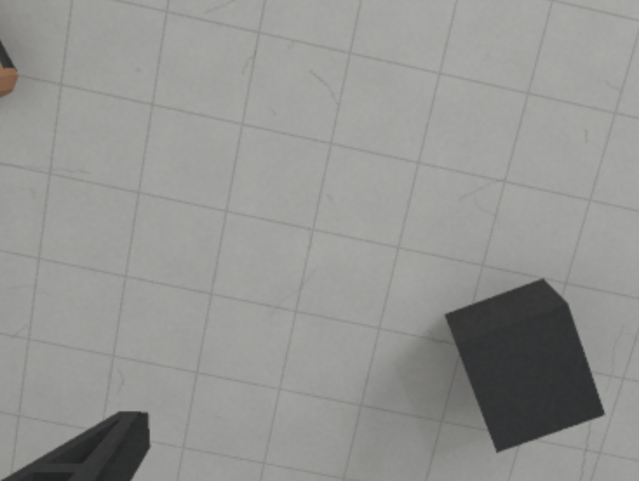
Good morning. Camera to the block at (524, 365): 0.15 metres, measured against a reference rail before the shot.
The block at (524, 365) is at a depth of 0.15 metres.
